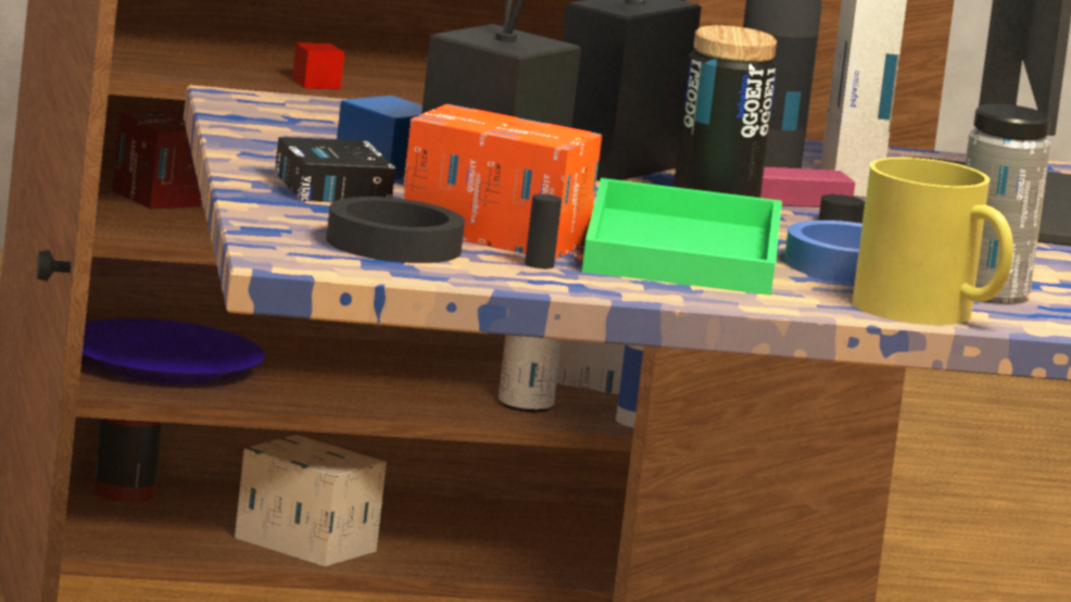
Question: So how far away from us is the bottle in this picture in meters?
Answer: about 4.64 m

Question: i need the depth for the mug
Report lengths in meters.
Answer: about 4.25 m

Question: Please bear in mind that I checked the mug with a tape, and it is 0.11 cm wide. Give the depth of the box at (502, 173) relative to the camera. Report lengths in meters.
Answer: about 4.33 m

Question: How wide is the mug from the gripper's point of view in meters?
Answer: I think there's been a mix-up: it looks like 0.11 m, not 0.11 cm.

